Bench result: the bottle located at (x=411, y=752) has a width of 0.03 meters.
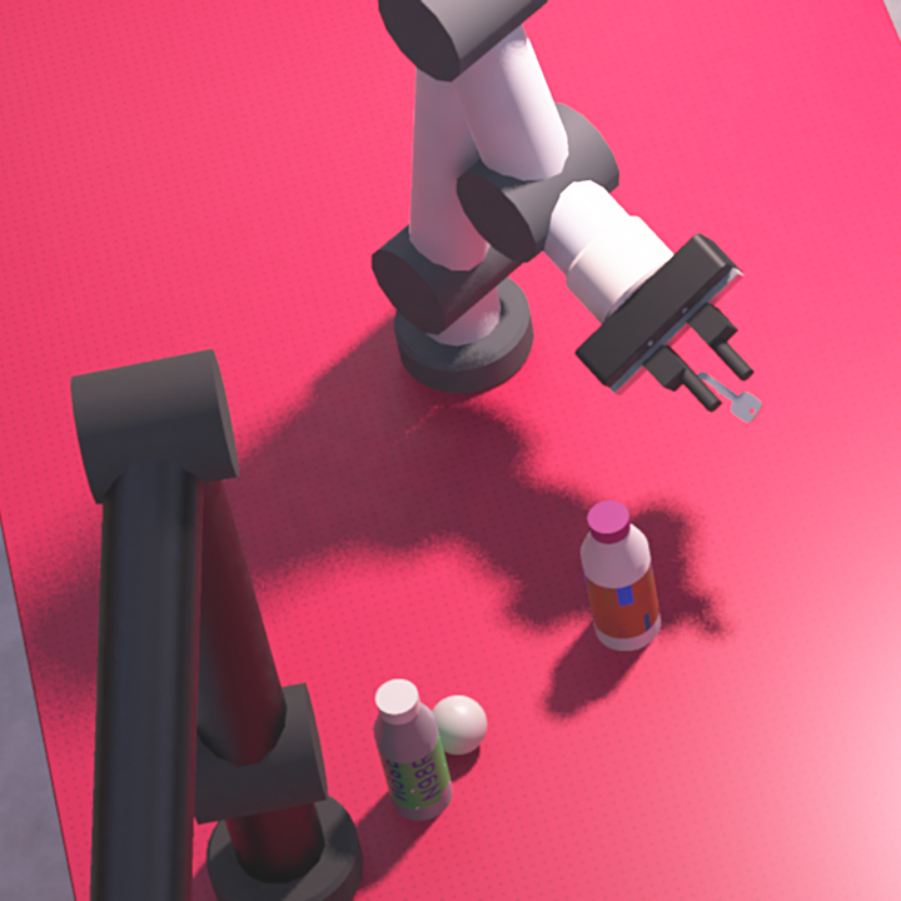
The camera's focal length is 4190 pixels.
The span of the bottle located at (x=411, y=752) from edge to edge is 0.03 meters.
